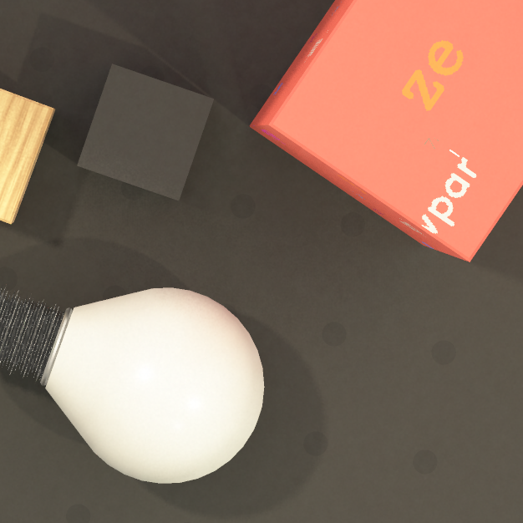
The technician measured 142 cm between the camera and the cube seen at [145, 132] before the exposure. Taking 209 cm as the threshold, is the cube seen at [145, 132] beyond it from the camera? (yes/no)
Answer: No.
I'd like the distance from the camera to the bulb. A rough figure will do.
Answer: 139 cm.
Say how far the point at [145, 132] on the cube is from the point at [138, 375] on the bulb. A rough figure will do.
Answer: 8 cm.
